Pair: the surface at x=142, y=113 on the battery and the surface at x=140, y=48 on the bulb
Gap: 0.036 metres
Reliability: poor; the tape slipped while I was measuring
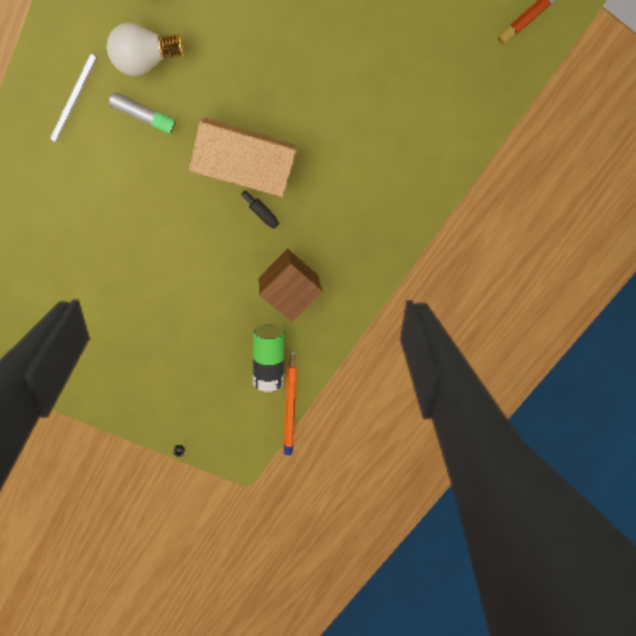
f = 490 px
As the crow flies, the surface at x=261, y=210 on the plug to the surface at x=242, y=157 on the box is 0.052 metres.
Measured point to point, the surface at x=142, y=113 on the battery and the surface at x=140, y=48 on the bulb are 0.044 metres apart.
